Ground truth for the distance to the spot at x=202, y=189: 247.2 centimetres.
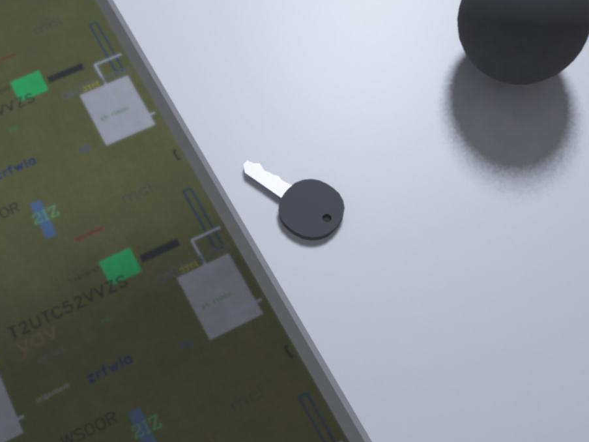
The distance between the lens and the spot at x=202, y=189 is 247.2 centimetres.
